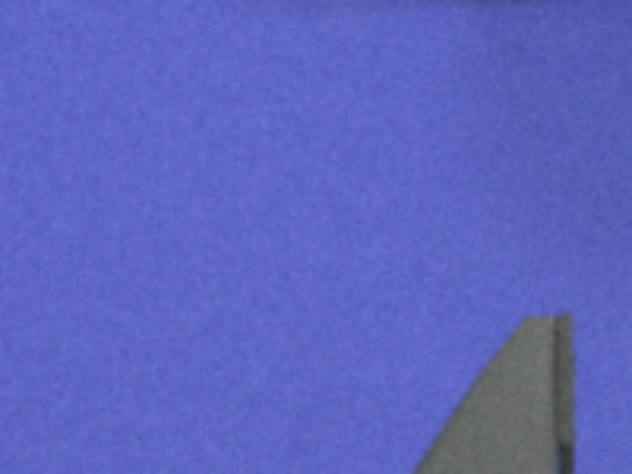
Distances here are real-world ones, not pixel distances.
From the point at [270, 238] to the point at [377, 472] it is 63 millimetres.
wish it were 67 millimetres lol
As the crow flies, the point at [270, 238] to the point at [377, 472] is 63 millimetres.
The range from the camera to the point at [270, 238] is 346 millimetres.
